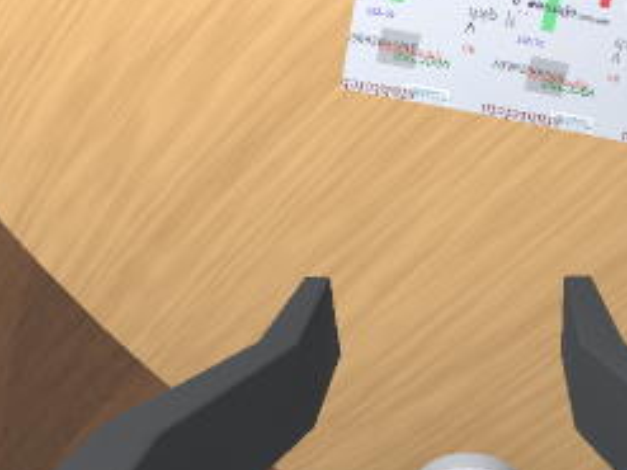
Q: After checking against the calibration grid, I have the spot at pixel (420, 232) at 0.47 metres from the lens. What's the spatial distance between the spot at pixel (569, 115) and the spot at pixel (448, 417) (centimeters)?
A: 29.9
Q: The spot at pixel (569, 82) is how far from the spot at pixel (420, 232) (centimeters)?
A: 16.1
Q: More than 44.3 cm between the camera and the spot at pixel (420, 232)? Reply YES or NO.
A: YES.
